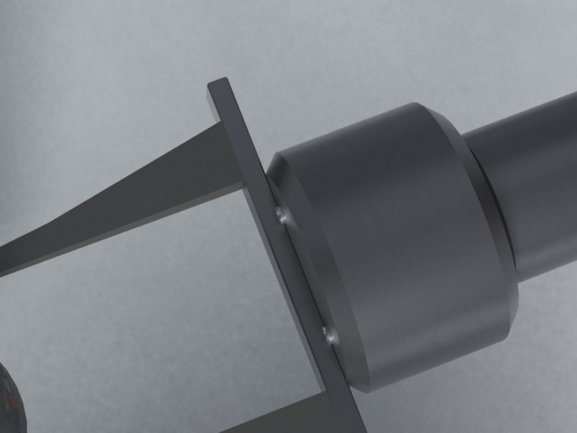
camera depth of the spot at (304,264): 439 mm.
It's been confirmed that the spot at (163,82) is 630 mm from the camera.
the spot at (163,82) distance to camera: 630 mm.
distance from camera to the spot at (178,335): 621 mm.
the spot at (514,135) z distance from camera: 445 mm.
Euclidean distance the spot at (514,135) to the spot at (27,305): 243 mm.
